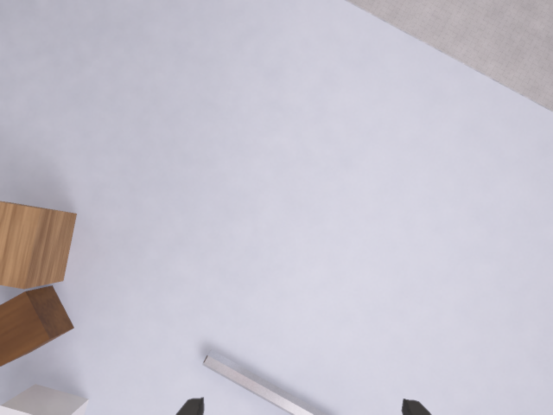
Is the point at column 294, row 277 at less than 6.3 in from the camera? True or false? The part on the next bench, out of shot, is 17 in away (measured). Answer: False
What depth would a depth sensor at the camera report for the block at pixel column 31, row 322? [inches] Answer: About 8 in
